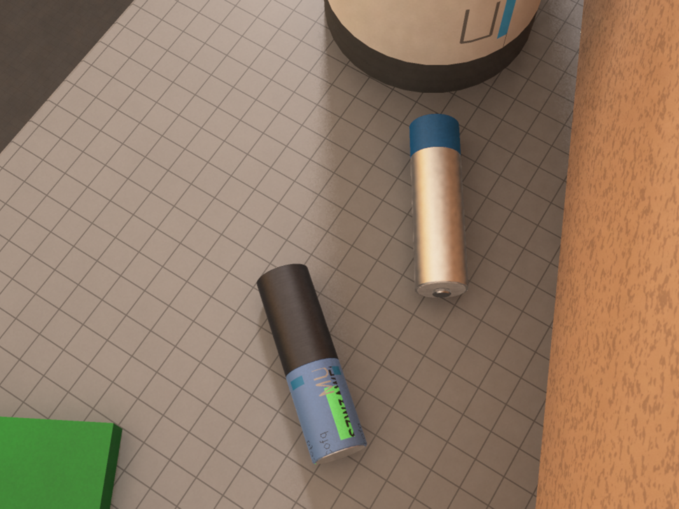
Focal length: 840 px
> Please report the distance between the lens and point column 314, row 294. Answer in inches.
8.6
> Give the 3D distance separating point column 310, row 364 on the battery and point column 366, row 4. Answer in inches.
3.8
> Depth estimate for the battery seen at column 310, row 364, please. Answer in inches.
8.2
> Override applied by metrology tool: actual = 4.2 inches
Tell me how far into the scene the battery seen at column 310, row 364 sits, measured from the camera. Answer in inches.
4.2
